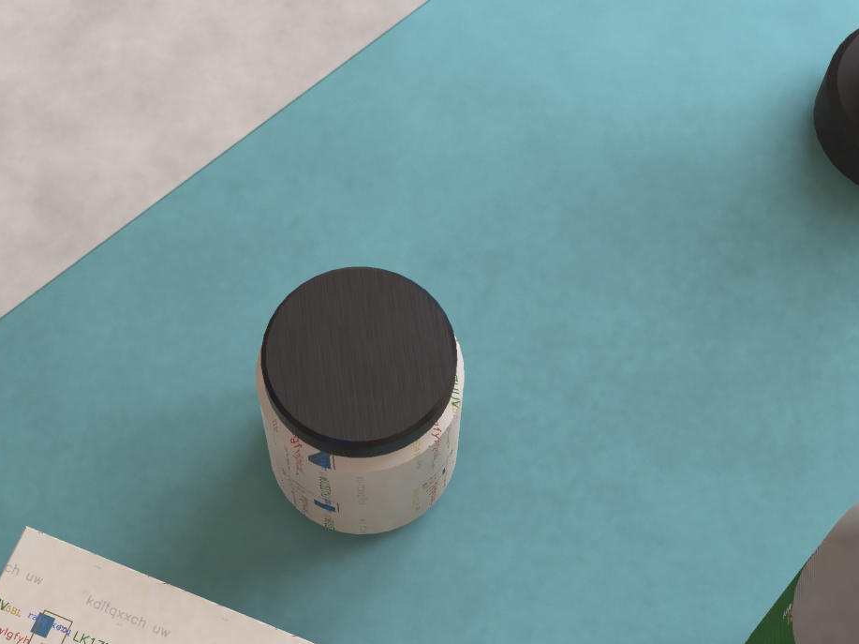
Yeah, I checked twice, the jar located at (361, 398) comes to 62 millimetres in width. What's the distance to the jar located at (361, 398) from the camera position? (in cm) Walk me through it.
Physical span = 6.2 cm (as stated)
Edge pixels: (262, 419), (464, 380)
Apparent span = sqrt((464 - 262)**2 + (419 - 380)**2) = 206 px
Focal length ~ 1750 px
Depth = focal length * physical span / apparent span = 1750 * 6.2 / 206 = 52.7 cm
